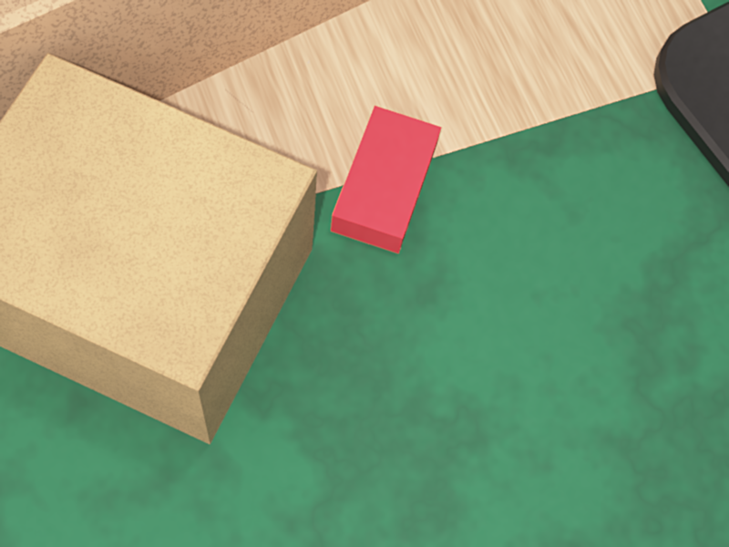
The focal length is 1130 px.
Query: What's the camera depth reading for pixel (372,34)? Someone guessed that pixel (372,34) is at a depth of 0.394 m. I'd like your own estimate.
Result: roughly 0.438 m
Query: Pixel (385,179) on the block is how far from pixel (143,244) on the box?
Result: roughly 0.102 m
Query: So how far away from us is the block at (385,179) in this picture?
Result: roughly 0.399 m
